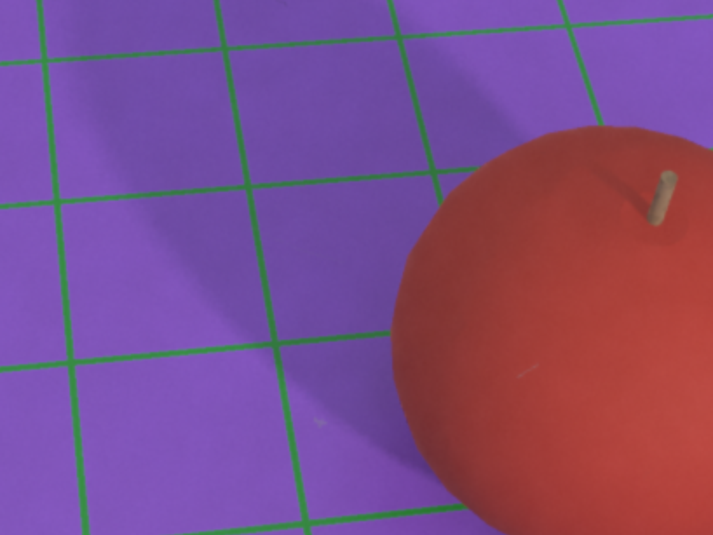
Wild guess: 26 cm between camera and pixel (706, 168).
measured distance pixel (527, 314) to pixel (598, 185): 2.5 cm
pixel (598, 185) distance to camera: 27.8 cm
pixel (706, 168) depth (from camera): 28.4 cm
